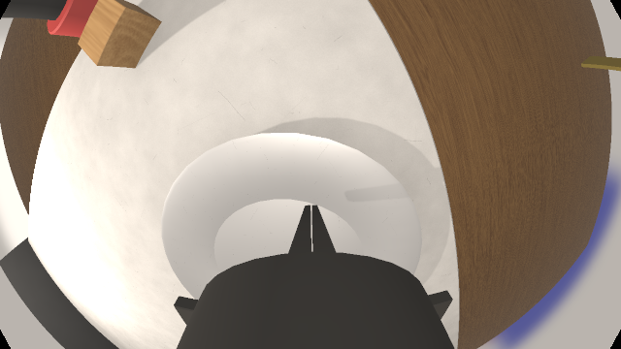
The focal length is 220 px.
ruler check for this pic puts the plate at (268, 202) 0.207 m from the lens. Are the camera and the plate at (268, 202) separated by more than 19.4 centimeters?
yes
